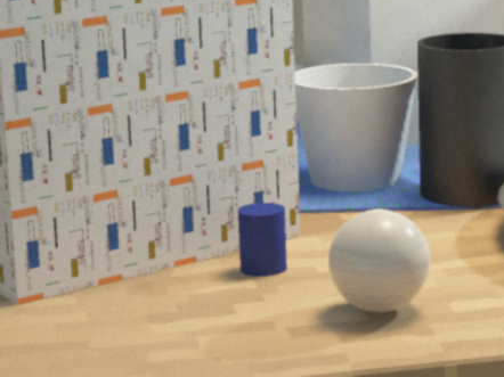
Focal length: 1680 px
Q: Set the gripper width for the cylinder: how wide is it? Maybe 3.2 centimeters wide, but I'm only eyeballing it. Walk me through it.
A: Depth ≈ 100.2 cm
Edge pixels: (240, 240), (285, 238)
Span in the image = √((285 − 240)² + (240 − 238)²) = 45 px
Physical span = depth × span in the image / focal length = 100.2 × 45 / 1680 = 2.7 cm
